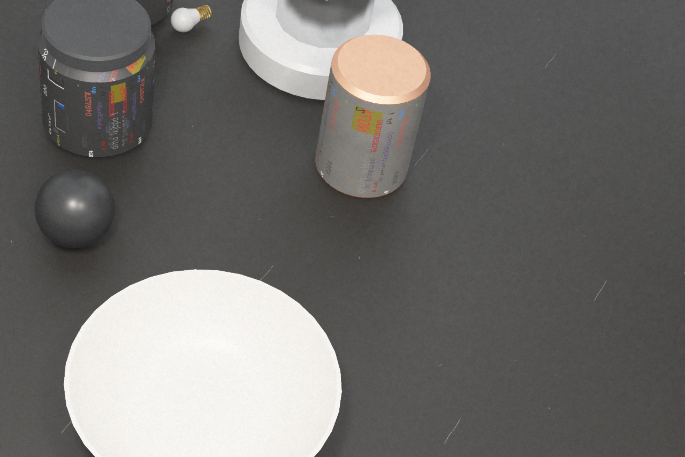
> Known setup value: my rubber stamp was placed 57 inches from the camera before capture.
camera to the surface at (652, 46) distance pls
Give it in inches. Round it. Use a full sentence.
The surface at (652, 46) sits 47 inches from the camera.
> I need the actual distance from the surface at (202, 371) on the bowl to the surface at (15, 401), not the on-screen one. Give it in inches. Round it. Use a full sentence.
The distance from the surface at (202, 371) on the bowl to the surface at (15, 401) is 5 inches.
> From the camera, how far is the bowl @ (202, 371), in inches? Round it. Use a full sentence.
The camera is separated from the bowl @ (202, 371) by 36 inches.
